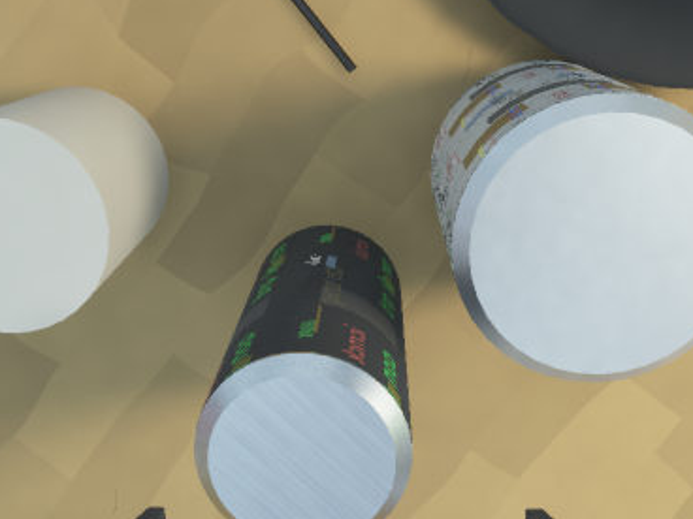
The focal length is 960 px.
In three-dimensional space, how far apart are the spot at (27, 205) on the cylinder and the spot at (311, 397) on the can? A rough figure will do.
10 cm.
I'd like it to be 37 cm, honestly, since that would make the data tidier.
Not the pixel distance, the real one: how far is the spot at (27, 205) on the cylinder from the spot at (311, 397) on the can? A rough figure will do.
10 cm.
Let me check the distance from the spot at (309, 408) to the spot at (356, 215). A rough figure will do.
14 cm.
